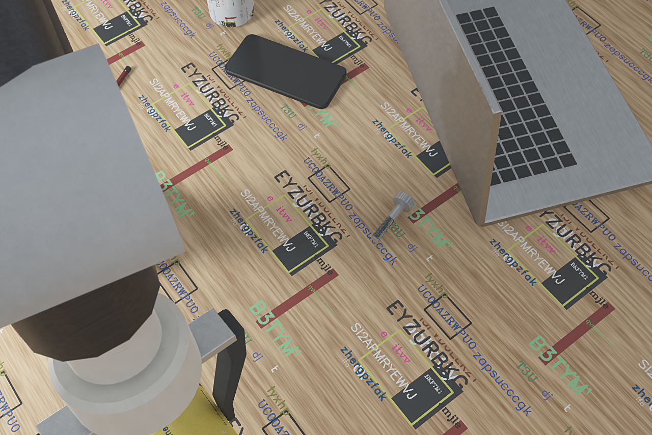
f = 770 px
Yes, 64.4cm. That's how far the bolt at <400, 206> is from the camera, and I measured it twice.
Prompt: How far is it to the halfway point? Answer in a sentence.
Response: It works out to 32.2cm.

